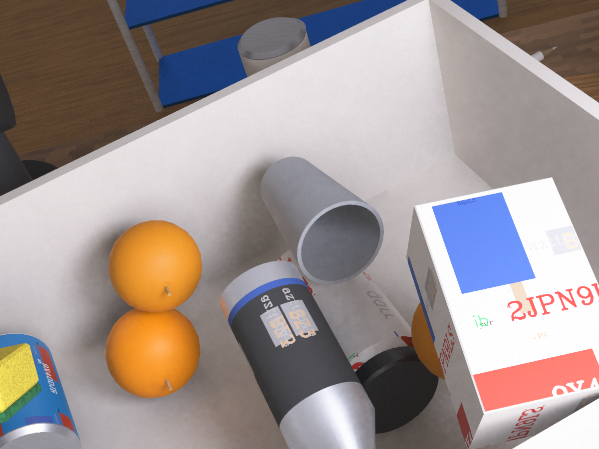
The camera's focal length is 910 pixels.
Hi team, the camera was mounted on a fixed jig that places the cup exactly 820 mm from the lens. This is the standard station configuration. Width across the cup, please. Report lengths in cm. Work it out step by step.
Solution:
Depth ≈ 82.0 cm (given)
Edge pixels: (292, 253), (341, 185)
Size in pixels = √((341 - 292)² + (253 - 185)²) = 84 px
True size = depth × size in pixels / focal length = 82.0 × 84 / 910 = 7.6 cm
